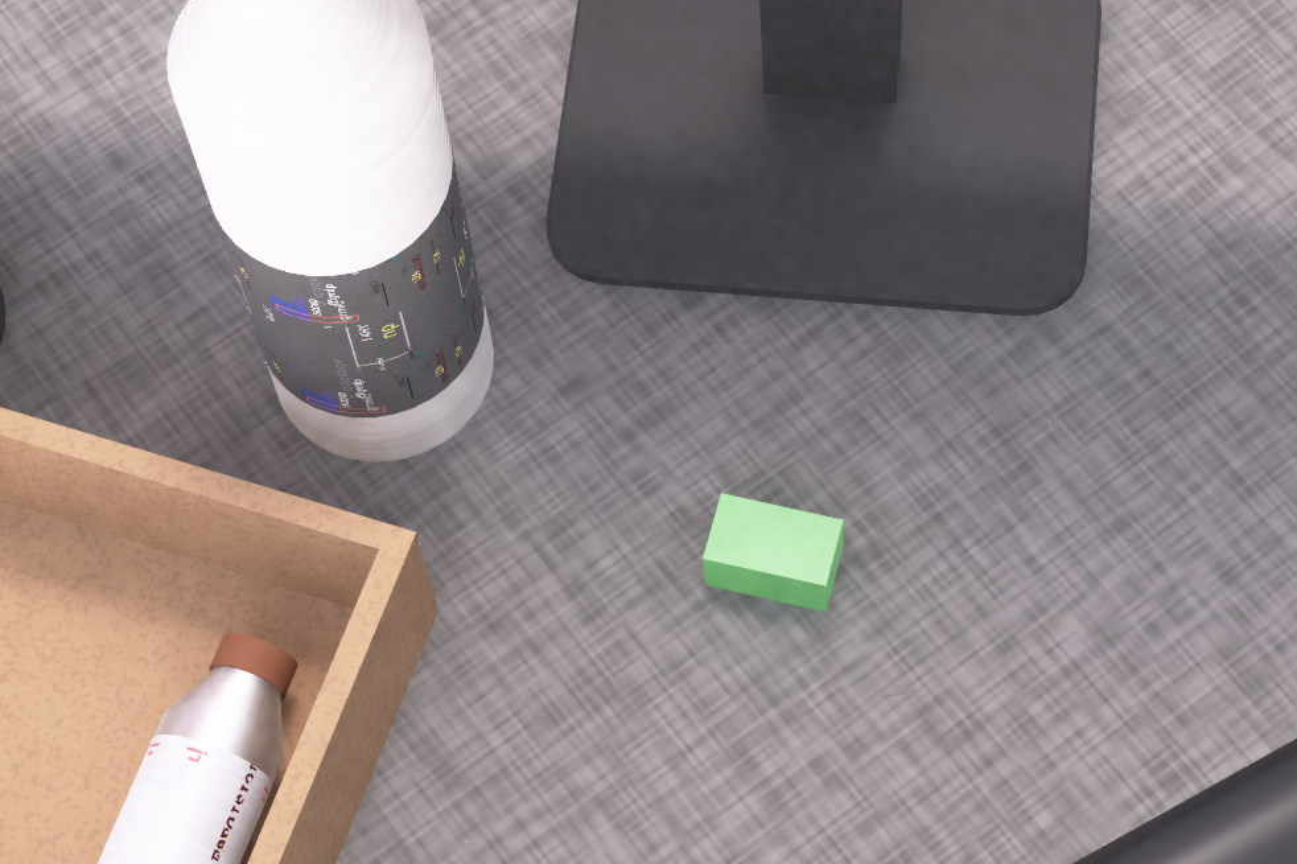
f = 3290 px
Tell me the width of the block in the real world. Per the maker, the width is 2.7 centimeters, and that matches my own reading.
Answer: 2.7 centimeters wide.
